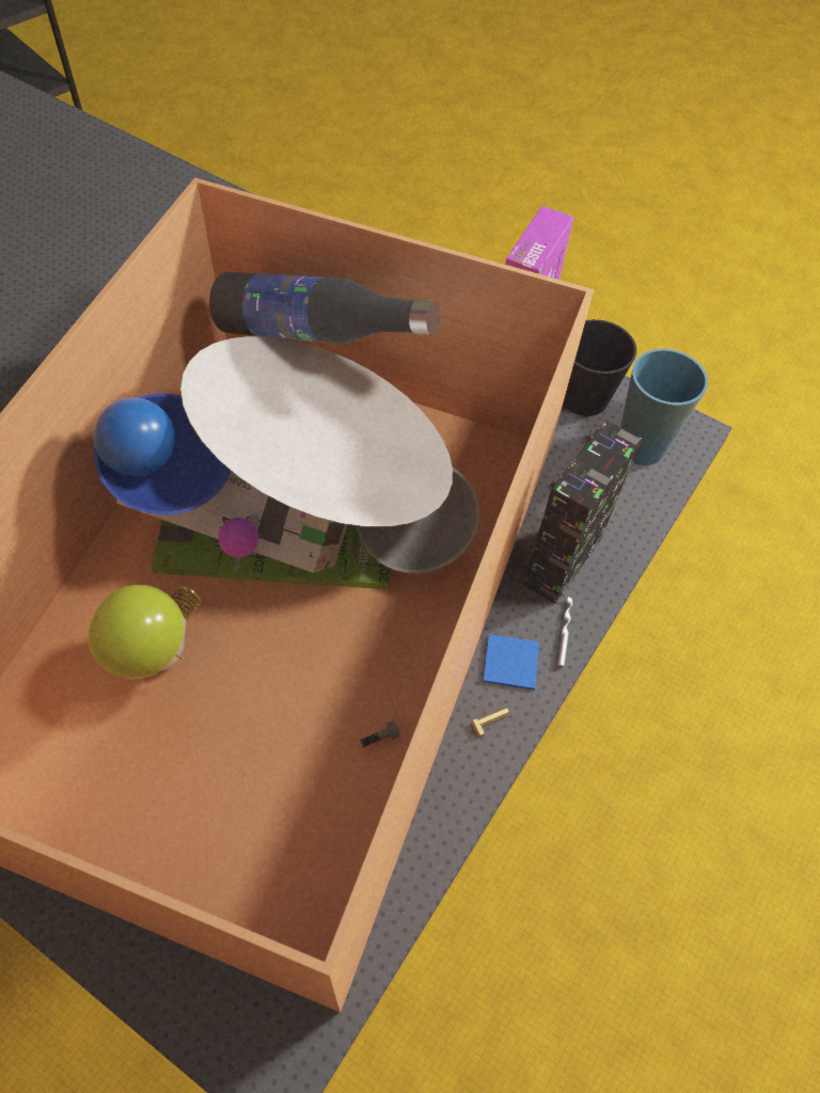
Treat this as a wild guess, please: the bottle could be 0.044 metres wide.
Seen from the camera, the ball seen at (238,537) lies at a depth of 0.782 metres.
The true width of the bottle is 0.057 metres.
